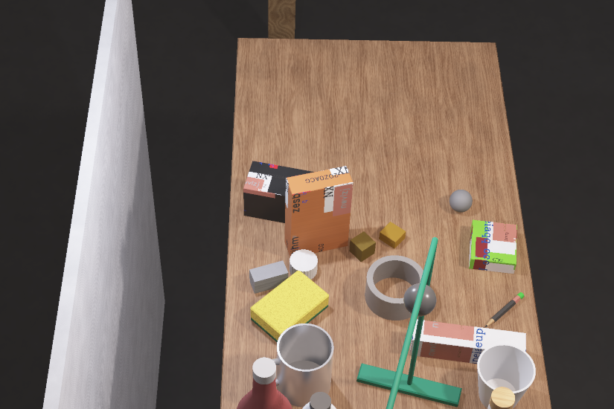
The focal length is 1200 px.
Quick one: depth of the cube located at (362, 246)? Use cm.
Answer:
About 200 cm.
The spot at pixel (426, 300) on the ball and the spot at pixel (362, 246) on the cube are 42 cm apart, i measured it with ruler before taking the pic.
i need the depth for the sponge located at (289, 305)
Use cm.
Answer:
About 175 cm.
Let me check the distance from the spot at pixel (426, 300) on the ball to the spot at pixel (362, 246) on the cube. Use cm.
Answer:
42 cm.
